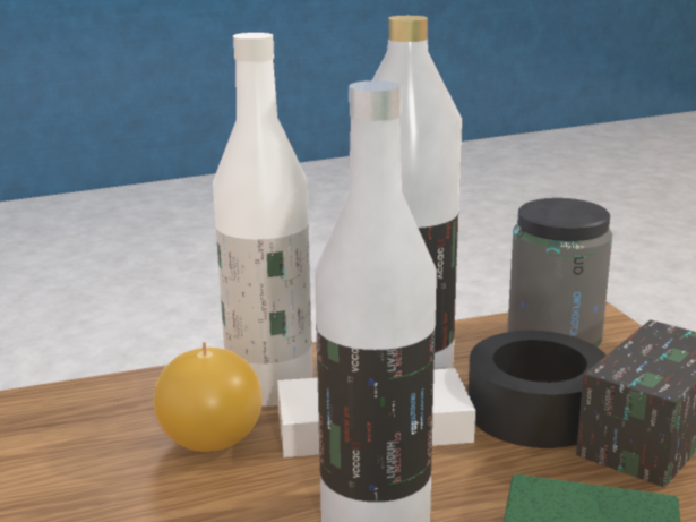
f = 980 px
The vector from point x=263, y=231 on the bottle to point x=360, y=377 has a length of 0.21 m.
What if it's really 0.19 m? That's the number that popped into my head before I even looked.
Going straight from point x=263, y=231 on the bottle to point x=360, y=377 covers 0.21 m.
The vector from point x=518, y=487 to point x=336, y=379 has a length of 0.146 m.
